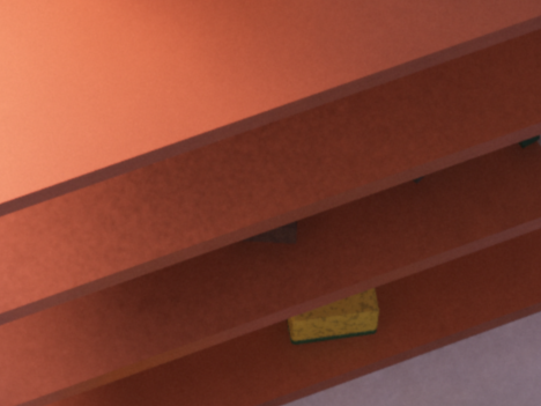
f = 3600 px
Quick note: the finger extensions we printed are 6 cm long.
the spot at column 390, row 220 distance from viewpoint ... 224 cm.
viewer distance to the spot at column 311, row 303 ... 222 cm.
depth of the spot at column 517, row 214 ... 224 cm.
